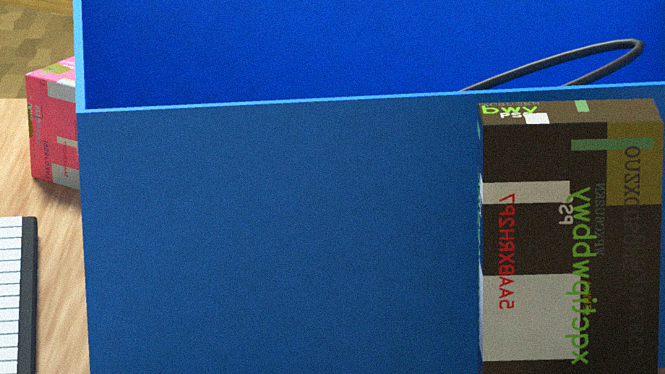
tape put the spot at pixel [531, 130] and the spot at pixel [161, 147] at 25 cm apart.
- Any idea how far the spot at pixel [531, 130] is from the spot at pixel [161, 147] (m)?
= 0.25
